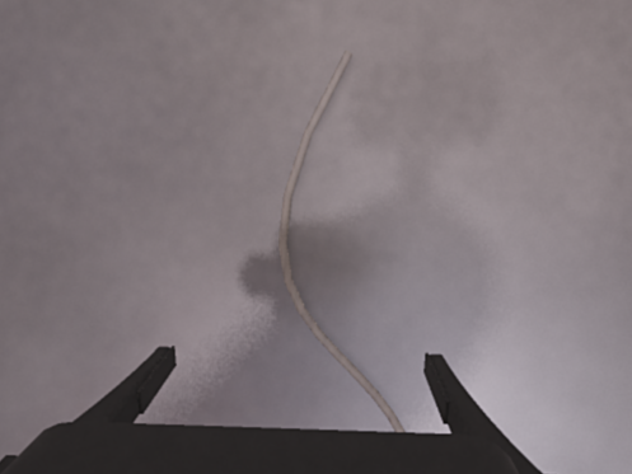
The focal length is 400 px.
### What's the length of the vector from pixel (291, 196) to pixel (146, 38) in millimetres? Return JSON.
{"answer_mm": 122}

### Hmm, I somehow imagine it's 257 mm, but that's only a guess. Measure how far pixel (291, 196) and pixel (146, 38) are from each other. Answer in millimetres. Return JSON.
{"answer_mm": 122}

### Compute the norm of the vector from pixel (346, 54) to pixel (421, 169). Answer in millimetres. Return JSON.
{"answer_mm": 71}

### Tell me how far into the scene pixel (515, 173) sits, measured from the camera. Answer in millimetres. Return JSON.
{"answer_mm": 198}

